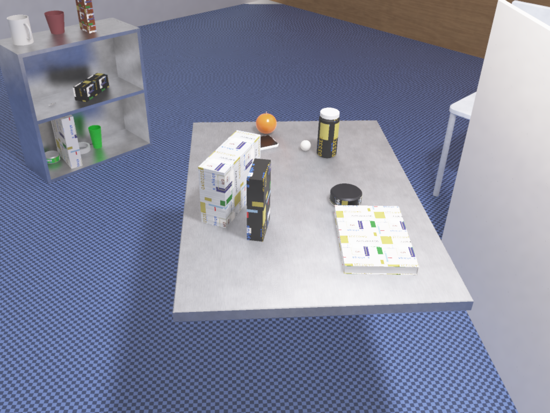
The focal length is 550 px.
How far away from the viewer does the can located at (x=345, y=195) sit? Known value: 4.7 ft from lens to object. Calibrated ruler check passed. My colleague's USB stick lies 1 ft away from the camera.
Seen from the camera, the can located at (x=345, y=195) lies at a depth of 4.7 ft.

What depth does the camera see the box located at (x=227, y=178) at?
Relative to the camera, the box located at (x=227, y=178) sits at a depth of 4.2 ft.

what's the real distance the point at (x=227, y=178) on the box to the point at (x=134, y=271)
The Euclidean distance from the point at (x=227, y=178) on the box to the point at (x=134, y=271) measures 3.3 ft.

